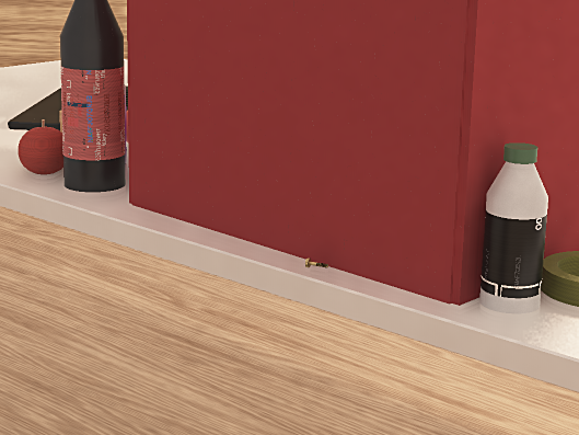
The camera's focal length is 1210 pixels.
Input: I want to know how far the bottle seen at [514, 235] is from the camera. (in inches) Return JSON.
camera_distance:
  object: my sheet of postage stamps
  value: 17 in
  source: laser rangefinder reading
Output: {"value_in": 42.7}
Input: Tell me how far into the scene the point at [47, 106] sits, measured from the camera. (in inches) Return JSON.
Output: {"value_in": 75.9}
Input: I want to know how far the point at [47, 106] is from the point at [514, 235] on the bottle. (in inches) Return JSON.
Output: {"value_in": 41.2}
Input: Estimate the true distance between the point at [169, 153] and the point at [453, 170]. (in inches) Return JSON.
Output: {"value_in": 15.6}
